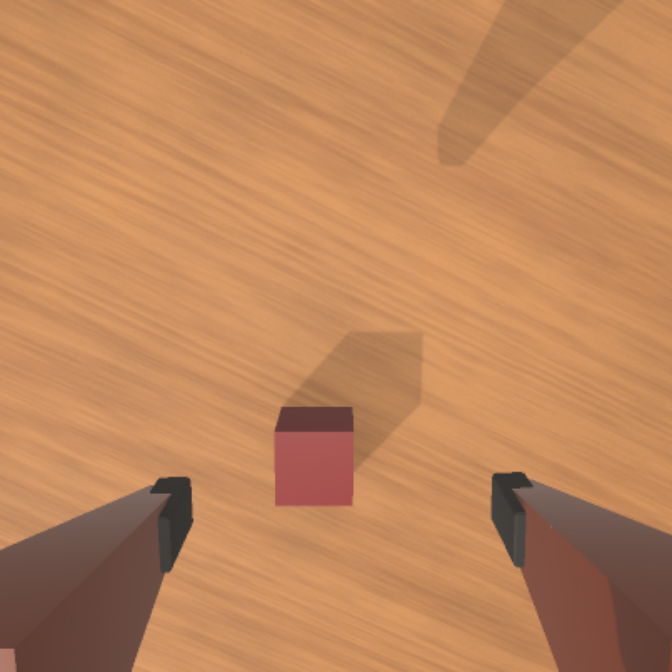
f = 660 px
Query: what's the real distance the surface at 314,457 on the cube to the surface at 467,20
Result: 14.7 cm
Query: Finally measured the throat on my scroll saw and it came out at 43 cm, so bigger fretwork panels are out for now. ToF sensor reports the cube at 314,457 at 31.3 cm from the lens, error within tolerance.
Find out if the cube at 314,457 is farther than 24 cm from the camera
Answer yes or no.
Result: Yes
